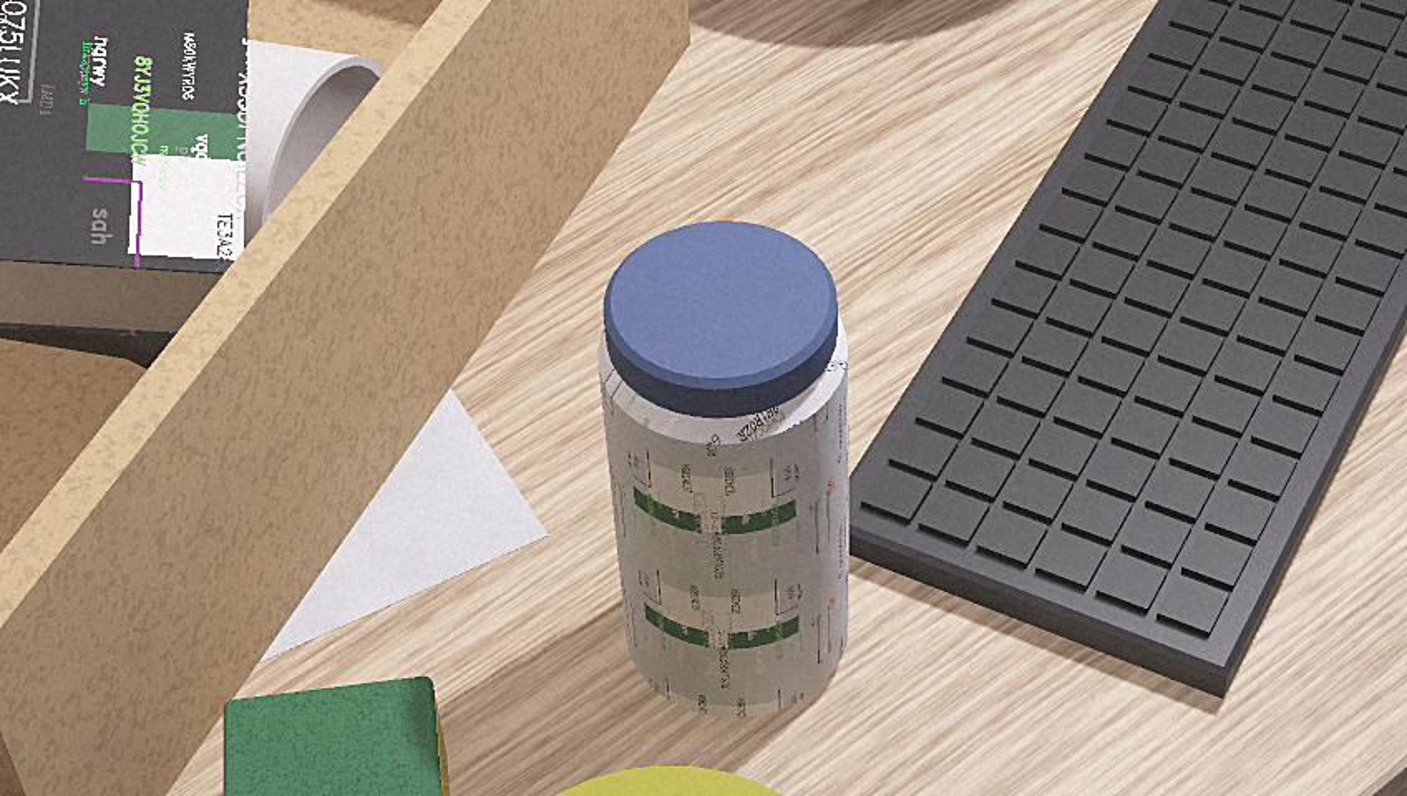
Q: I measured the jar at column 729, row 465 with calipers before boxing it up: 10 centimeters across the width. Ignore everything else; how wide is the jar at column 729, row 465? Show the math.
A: Physical span ≈ 10.0 cm (from the question)
Answer: 10.0 cm
